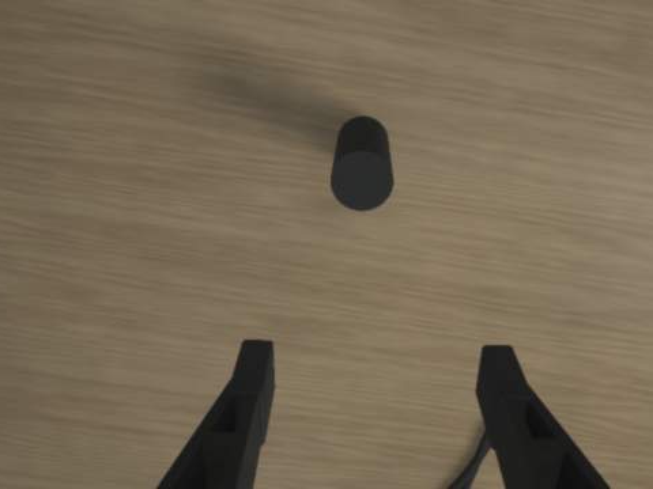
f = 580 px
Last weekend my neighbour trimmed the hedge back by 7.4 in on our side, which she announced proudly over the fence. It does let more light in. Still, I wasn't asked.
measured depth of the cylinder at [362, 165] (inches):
11
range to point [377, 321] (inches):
15
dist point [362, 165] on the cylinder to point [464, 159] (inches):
4
